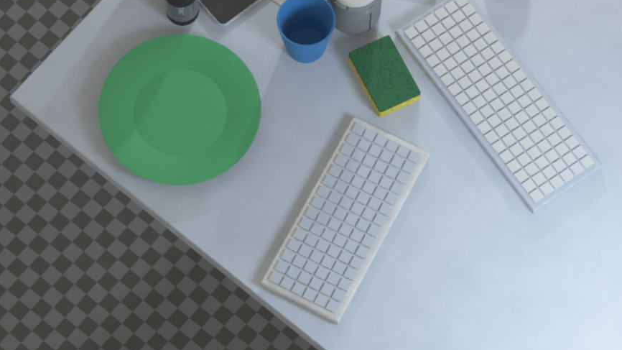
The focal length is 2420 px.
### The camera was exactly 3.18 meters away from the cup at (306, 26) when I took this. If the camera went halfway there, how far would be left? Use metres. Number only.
1.59

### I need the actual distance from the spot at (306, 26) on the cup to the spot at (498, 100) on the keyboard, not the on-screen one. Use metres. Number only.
0.27

